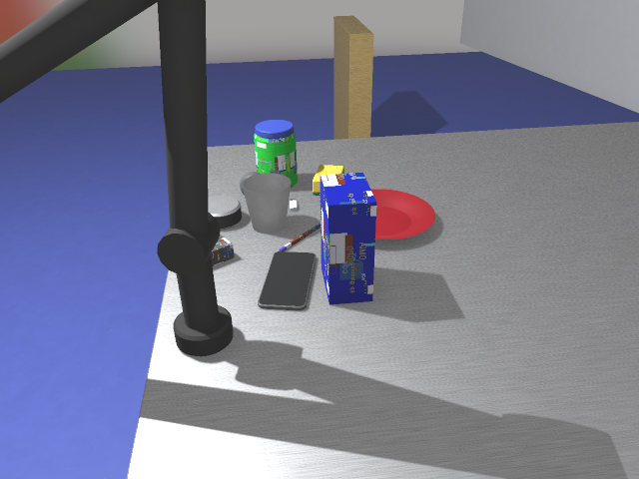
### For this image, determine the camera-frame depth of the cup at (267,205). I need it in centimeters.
approx. 98.7 centimeters

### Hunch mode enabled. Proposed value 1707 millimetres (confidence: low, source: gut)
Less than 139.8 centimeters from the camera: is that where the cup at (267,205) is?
yep

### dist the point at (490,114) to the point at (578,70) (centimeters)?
approx. 102.1 centimeters

